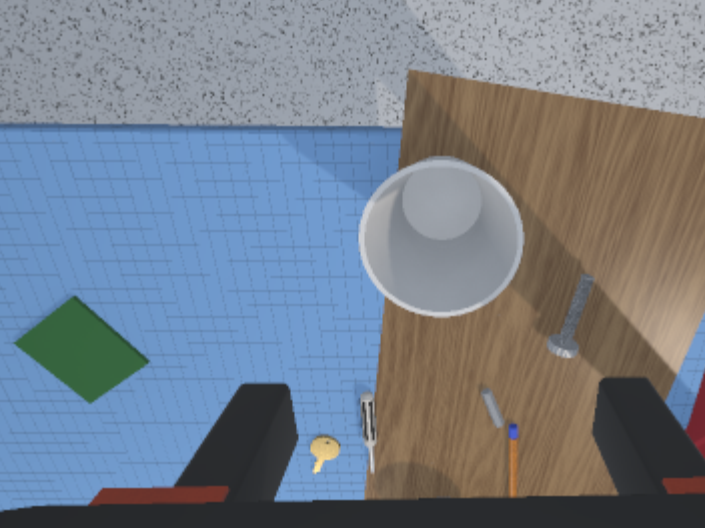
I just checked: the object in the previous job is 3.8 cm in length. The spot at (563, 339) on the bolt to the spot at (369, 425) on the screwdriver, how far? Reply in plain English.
Between the spot at (563, 339) on the bolt and the spot at (369, 425) on the screwdriver, the distance is 17.8 cm.

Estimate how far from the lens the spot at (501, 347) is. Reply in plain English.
Along the camera's viewing axis, the spot at (501, 347) is 36.4 cm out.

